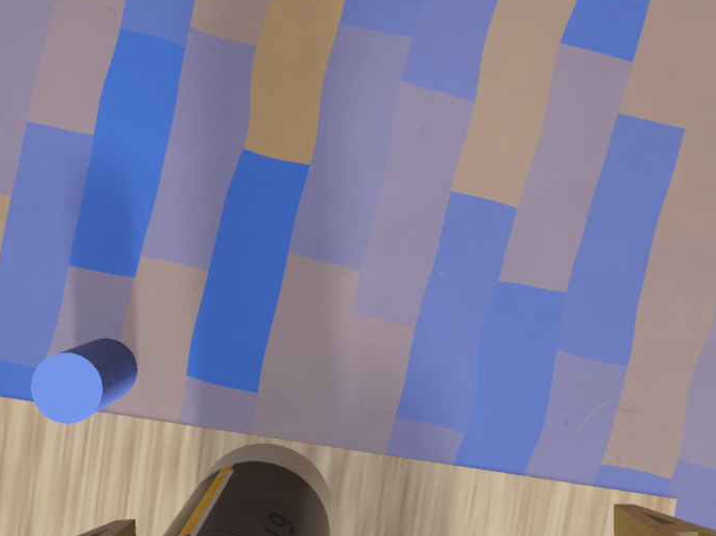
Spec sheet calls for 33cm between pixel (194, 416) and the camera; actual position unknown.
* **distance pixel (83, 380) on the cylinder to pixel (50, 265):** 5cm
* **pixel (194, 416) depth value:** 18cm
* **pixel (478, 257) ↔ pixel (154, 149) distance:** 11cm
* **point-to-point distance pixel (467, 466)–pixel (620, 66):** 14cm
